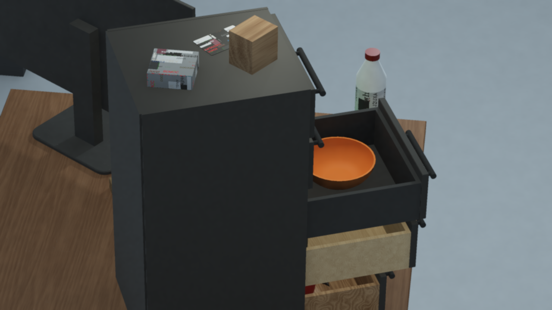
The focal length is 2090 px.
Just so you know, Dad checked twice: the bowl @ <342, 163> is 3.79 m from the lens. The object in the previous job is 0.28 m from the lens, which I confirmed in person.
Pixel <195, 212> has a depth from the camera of 3.51 m.
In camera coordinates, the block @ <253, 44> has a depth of 3.43 m.
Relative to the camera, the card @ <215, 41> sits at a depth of 3.54 m.
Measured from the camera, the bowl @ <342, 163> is 3.79 m away.
